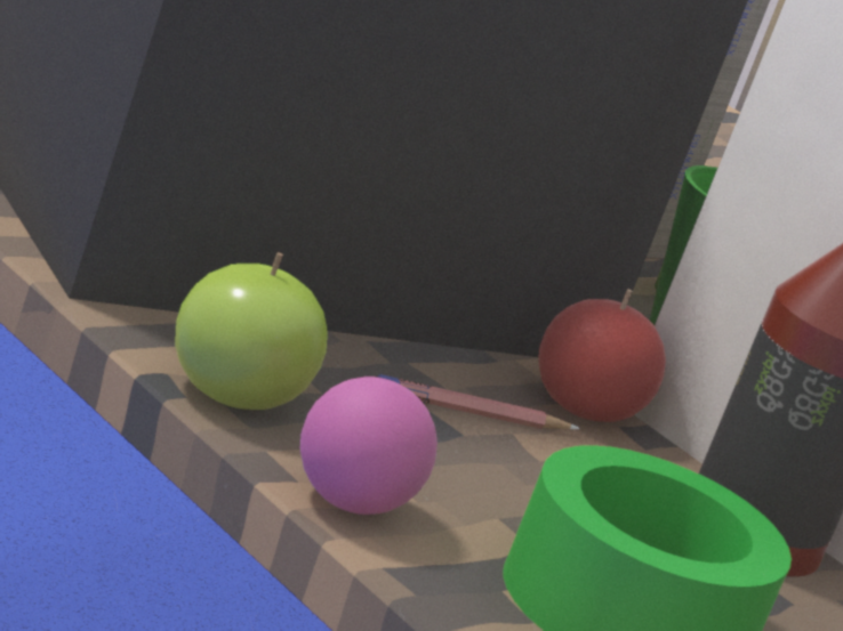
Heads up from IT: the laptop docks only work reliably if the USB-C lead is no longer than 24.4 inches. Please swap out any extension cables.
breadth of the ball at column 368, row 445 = 2.2 inches.
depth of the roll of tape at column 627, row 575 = 36.8 inches.
